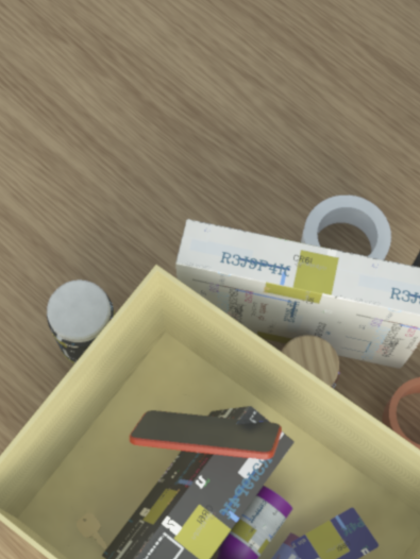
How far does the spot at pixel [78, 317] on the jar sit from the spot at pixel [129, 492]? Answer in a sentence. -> The distance from the spot at pixel [78, 317] on the jar to the spot at pixel [129, 492] is 22.3 cm.
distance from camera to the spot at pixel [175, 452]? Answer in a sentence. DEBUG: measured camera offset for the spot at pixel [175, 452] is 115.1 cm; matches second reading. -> The distance between the lens and the spot at pixel [175, 452] is 115.1 cm.
